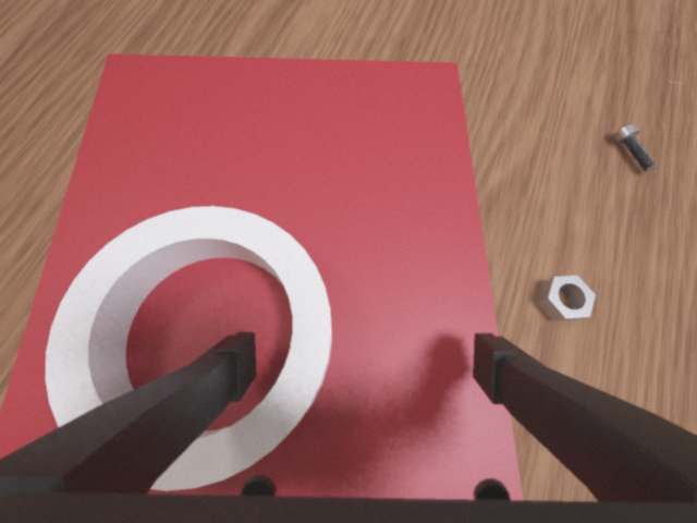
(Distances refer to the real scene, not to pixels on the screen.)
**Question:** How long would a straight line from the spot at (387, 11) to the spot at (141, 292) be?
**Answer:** Approximately 0.228 metres

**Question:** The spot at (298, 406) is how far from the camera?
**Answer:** Approximately 0.122 metres

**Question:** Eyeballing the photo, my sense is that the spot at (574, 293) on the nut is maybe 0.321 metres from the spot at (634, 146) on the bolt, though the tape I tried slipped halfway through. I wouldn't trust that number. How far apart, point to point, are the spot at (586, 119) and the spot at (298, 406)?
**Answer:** Approximately 0.224 metres

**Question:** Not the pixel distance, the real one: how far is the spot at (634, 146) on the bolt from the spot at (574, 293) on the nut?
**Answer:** Approximately 0.097 metres

